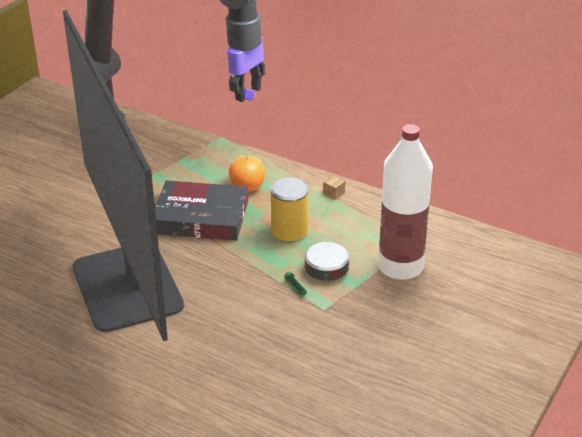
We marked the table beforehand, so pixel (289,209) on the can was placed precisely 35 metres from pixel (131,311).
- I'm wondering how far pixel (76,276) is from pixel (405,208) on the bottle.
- 0.64 metres
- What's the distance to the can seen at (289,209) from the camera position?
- 2.12 metres
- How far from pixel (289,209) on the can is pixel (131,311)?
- About 0.37 metres, going by the photo. Is 35 metres a typo?
